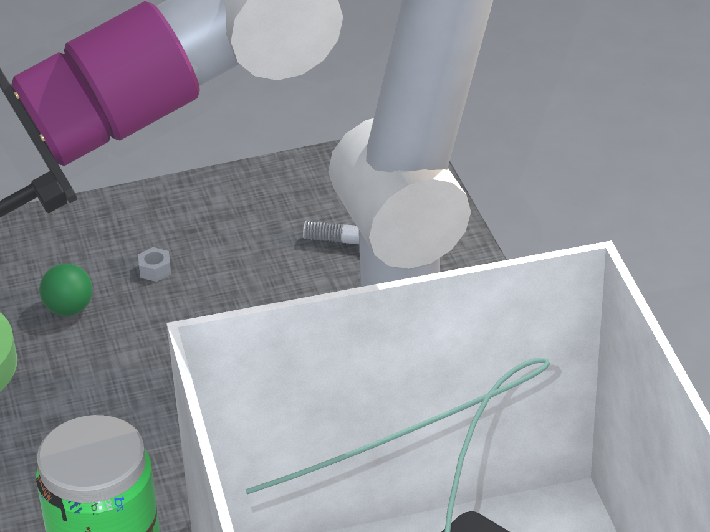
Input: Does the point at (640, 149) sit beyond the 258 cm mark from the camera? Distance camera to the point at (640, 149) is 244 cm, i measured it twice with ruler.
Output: No
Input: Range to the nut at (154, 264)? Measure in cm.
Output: About 141 cm
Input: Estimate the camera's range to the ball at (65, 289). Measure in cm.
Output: About 136 cm
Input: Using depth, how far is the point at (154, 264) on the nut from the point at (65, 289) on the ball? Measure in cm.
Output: About 8 cm
